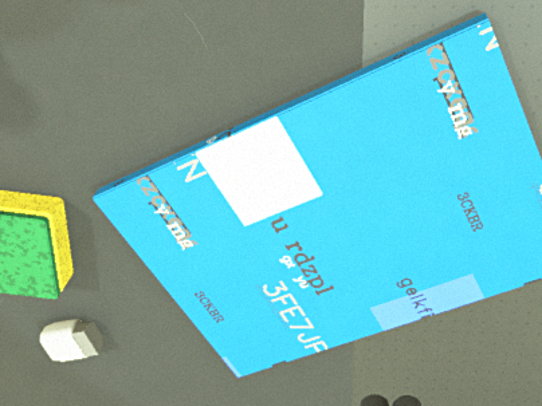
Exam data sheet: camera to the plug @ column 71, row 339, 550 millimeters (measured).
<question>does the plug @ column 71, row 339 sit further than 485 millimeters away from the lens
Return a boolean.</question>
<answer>true</answer>
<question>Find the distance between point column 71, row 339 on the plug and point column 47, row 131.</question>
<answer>186 millimeters</answer>
